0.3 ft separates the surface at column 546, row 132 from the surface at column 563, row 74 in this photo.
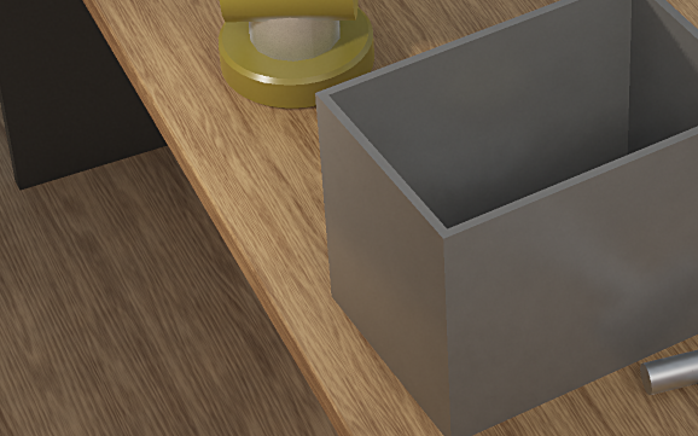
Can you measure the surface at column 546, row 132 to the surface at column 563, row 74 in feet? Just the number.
0.3
